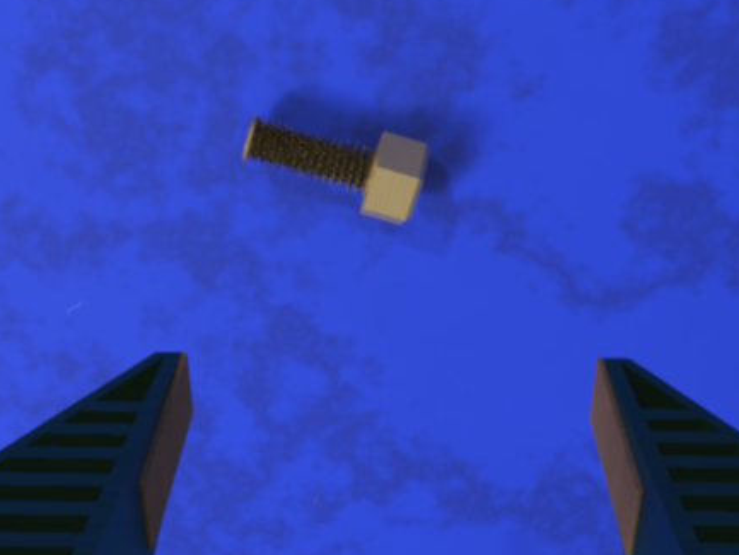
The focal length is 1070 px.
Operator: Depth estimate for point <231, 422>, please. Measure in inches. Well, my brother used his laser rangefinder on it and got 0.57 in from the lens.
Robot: I think there's been a mix-up: it looks like 11.8 in, not 0.57 in.
